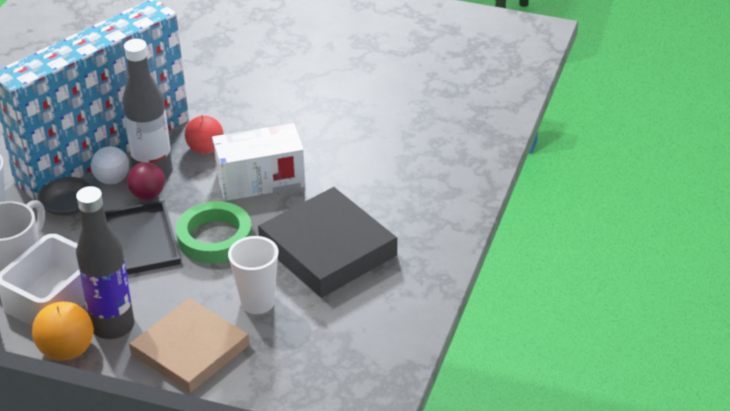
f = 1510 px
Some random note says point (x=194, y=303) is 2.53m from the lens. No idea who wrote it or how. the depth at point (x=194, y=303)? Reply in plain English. The depth at point (x=194, y=303) is 2.08m.
